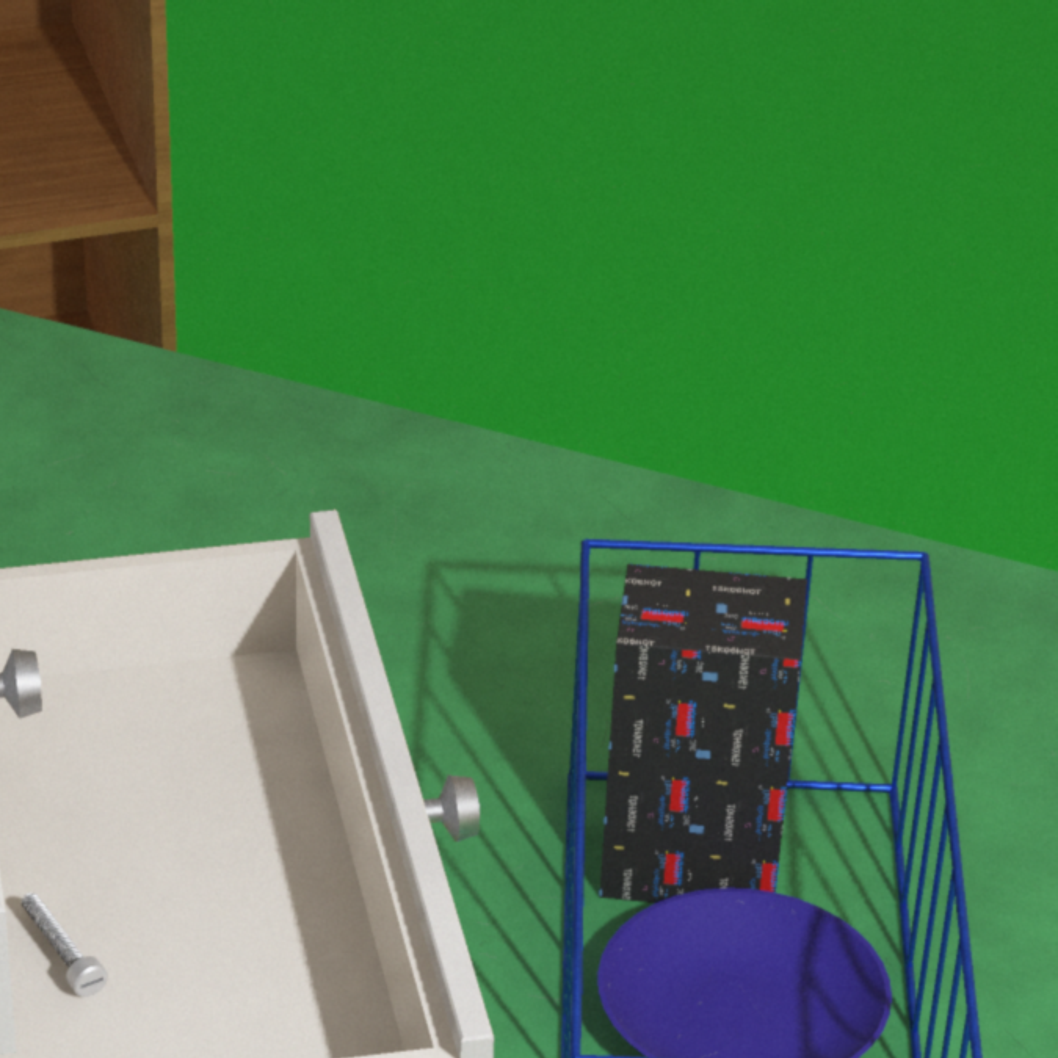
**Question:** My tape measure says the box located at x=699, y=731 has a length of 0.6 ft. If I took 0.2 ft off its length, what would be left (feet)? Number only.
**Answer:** 0.4

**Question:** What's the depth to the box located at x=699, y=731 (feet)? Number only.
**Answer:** 6.2

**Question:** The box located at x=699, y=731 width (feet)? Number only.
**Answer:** 0.3

